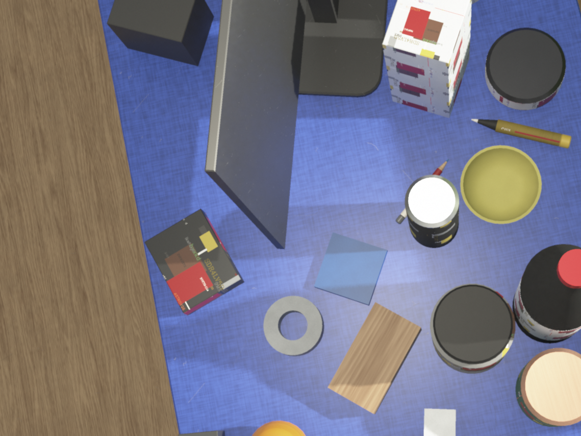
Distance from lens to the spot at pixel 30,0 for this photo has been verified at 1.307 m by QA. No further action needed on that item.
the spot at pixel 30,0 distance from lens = 1.307 m
